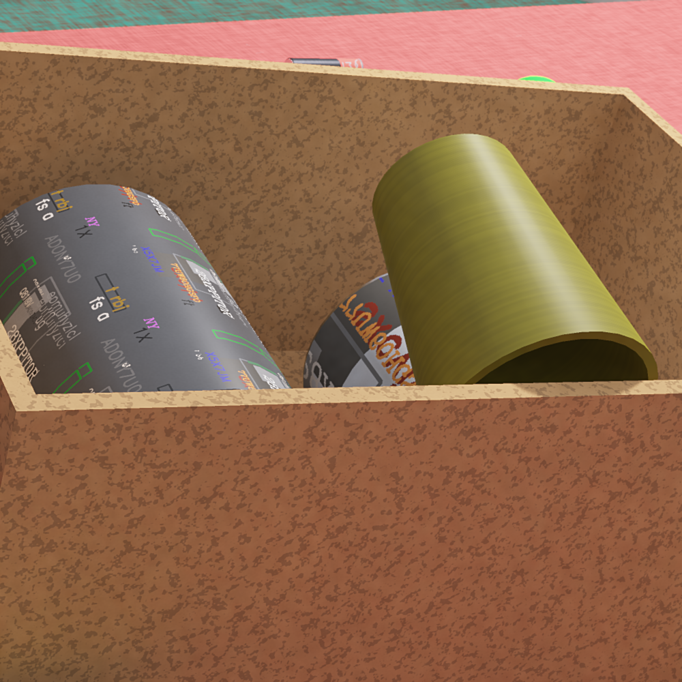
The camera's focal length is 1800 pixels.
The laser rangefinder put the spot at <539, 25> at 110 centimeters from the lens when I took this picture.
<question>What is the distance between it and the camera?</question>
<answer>110 centimeters</answer>
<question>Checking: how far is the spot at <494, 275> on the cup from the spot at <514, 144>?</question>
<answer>18.8 centimeters</answer>
